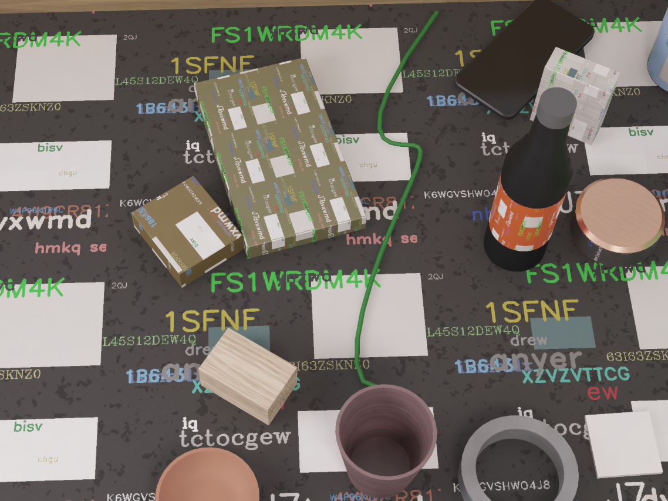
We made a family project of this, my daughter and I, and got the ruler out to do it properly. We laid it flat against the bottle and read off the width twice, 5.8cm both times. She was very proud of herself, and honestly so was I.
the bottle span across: 5.8cm
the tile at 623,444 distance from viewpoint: 110cm
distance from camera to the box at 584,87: 119.8cm
